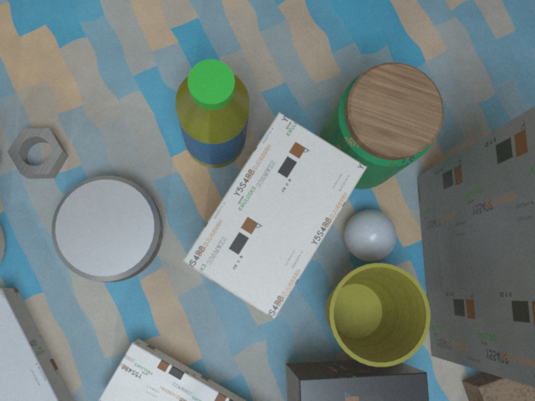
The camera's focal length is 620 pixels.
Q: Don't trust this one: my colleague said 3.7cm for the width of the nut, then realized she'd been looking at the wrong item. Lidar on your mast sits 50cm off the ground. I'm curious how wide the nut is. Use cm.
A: Approximately 4.3cm.
